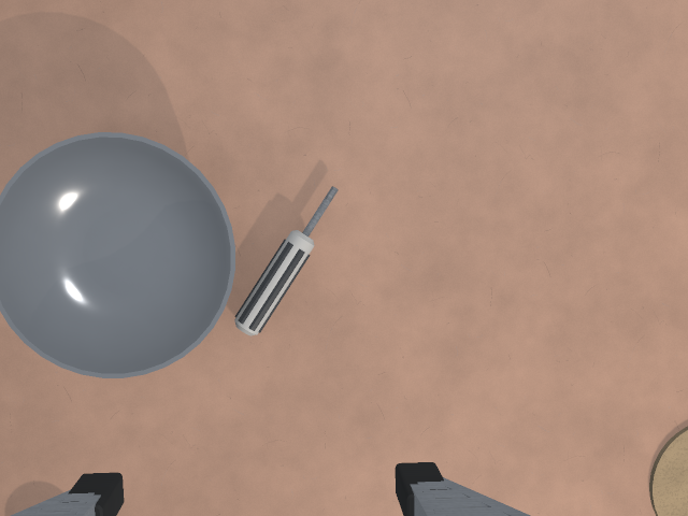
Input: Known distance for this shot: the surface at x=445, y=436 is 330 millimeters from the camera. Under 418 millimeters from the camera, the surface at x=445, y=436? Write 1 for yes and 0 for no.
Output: 1
